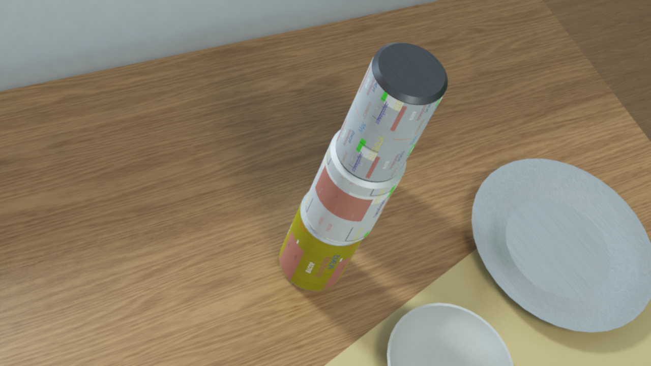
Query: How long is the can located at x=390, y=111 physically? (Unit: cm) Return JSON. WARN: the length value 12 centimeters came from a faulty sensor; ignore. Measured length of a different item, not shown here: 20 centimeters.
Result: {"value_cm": 13.1}
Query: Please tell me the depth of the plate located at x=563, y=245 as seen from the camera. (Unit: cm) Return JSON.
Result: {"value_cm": 111.3}
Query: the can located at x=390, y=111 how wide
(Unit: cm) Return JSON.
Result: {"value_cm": 6.4}
